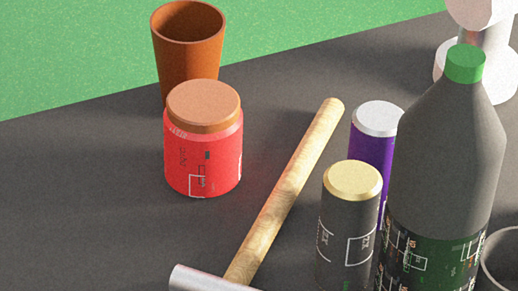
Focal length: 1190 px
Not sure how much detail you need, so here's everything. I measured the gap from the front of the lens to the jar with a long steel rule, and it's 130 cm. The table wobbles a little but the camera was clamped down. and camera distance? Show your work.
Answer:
Distance ≈ 130.0 cm (given)
Answer: 130.0 cm
